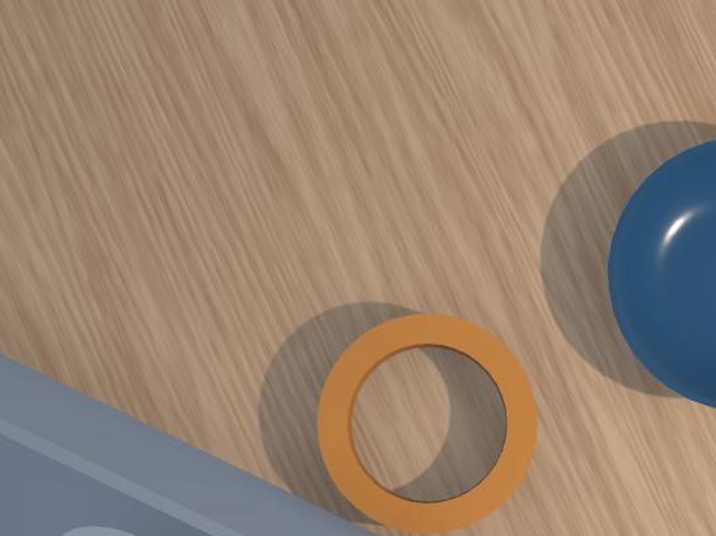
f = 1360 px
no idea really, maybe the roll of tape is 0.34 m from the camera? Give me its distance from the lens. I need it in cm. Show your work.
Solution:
Physical size ~ 10.4 cm
Endpoints: (318, 423), (537, 423)
Apparent size = 537 - 318 = 219 px
Depth = focal length * physical size / apparent size = 1360 * 10.4 / 219 = 64.6 cm
